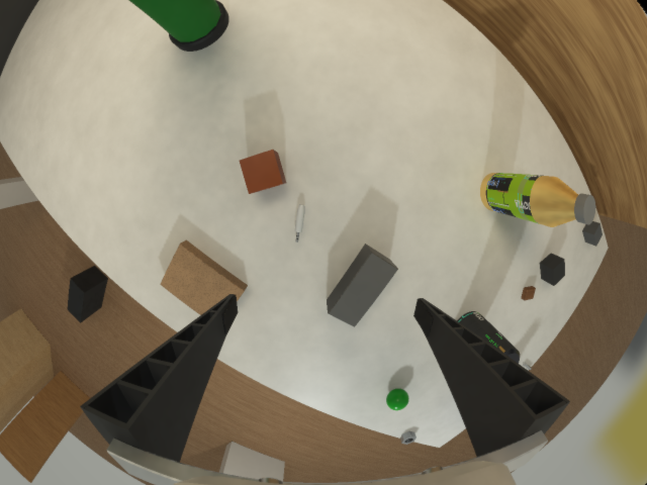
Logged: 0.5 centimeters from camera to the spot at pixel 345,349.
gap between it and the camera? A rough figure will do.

I think there's been a mix-up: it looks like 38 centimeters, not 0.5 centimeters.

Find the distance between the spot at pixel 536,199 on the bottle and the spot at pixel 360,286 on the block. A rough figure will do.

24 centimeters.

